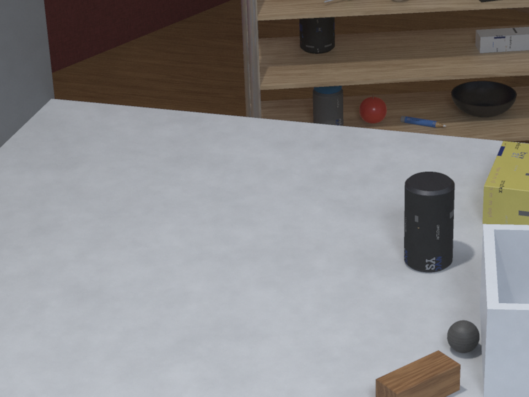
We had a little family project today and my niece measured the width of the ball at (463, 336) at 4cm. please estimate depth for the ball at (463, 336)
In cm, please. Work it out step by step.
Real size = 4.0 cm (given)
Opposite edges: (451, 325), (474, 348)
Apparent size = sqrt((474 - 451)^2 + (348 - 325)^2) = 33 px
Focal length ≈ 1470 px
Distance from the camera = focal length * real size / apparent size = 1470 * 4.0 / 33 = 178.2 cm
